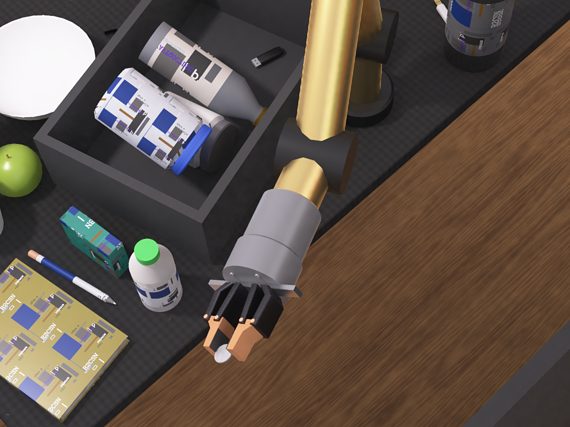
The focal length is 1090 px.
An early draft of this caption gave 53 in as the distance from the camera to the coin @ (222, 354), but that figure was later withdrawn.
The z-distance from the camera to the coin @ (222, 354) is 42.9 in.
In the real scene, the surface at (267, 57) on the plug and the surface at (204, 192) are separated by 9.3 in, point to point.
